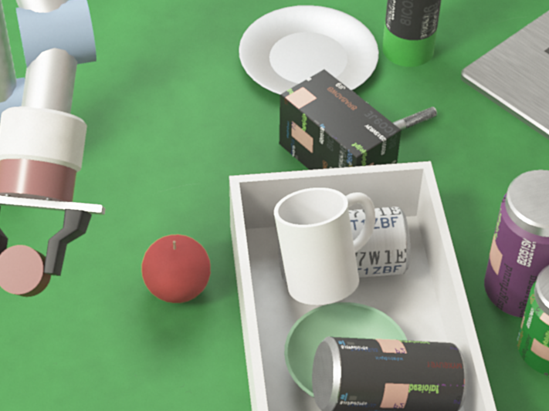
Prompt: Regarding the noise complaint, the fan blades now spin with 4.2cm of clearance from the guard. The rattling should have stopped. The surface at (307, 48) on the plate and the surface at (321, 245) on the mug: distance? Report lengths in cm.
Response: Approx. 41.8cm

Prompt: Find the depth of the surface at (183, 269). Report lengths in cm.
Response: Approx. 119.1cm

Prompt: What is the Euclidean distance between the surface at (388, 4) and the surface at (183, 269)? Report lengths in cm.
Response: Approx. 42.6cm

